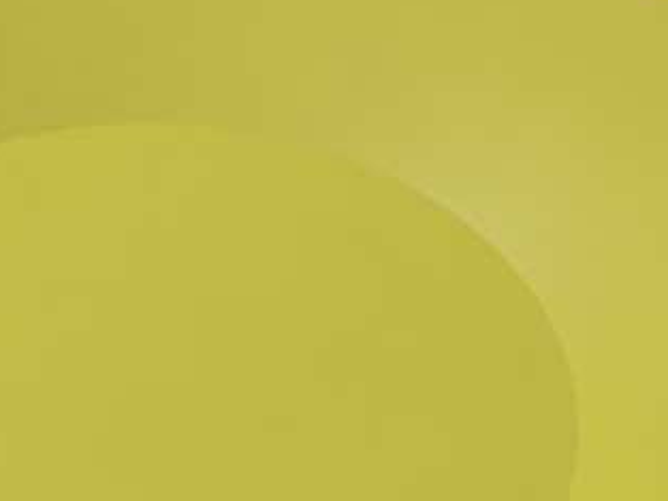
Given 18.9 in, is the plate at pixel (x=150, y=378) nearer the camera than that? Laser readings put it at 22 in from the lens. nope
